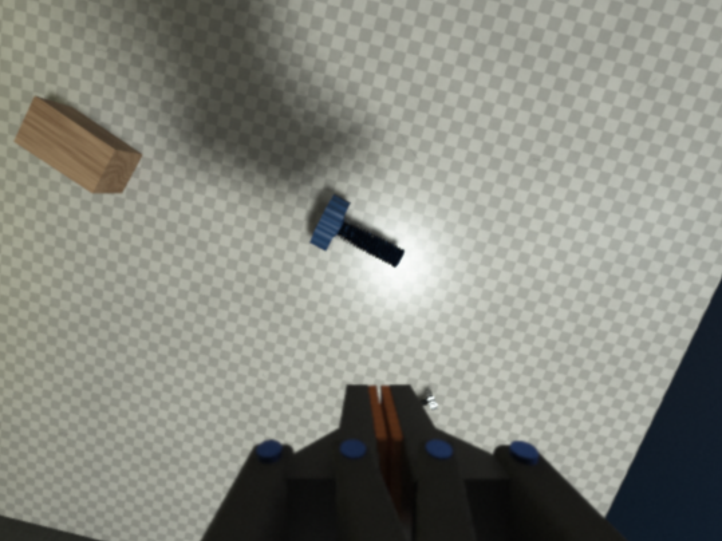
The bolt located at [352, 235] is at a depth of 312 mm.
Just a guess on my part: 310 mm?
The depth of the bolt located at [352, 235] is 312 mm.
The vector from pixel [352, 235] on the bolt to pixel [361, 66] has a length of 146 mm.
